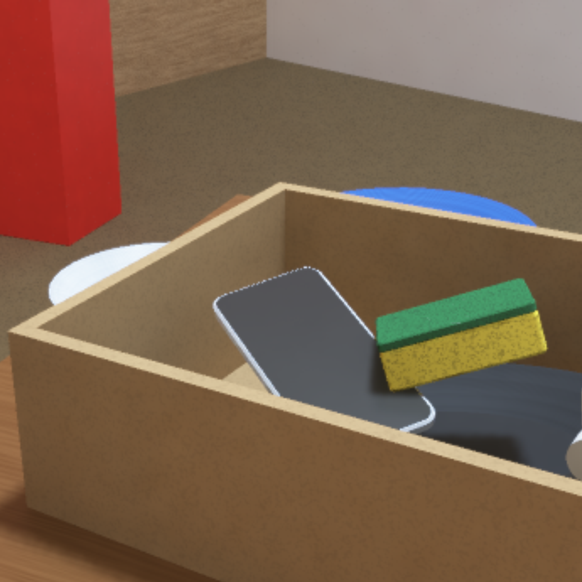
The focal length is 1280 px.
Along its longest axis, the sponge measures 3.3 inches.
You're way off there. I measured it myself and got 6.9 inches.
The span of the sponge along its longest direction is 6.9 inches.
